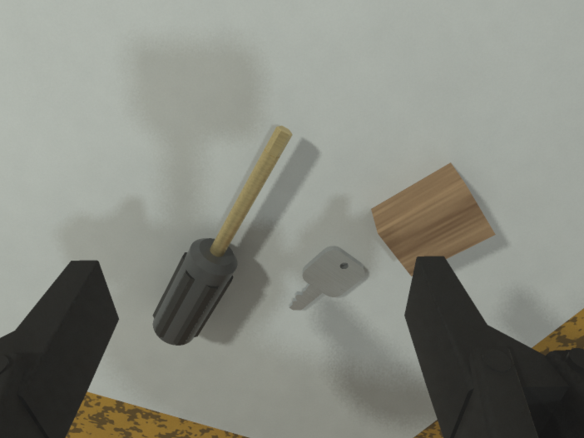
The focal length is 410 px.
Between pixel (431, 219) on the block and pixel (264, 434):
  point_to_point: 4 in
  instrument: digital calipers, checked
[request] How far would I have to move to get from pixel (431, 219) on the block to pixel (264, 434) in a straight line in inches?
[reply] I get 4 in.
